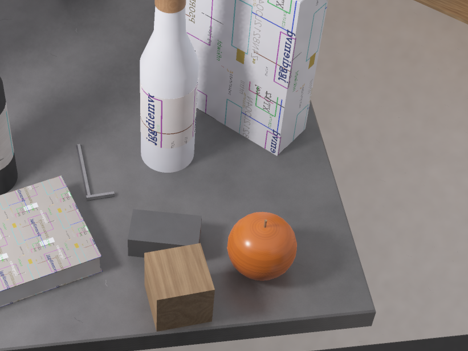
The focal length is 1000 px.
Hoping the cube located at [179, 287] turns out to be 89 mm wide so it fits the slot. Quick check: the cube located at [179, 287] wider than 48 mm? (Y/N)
Y
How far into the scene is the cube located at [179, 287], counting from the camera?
roughly 952 mm
